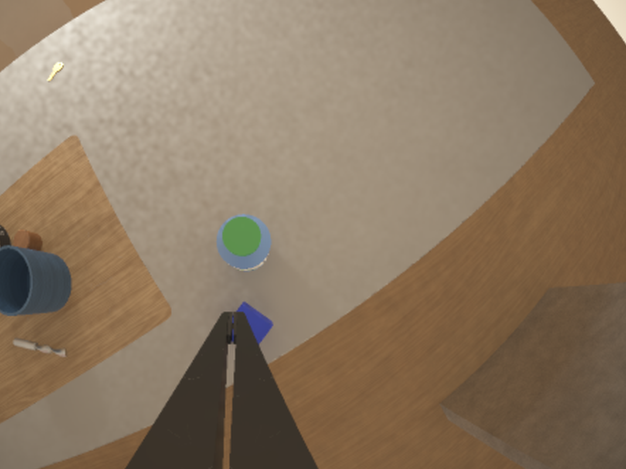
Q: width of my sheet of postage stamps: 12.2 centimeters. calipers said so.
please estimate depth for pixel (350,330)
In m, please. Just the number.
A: 1.057
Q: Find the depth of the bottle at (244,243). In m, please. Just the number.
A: 0.245
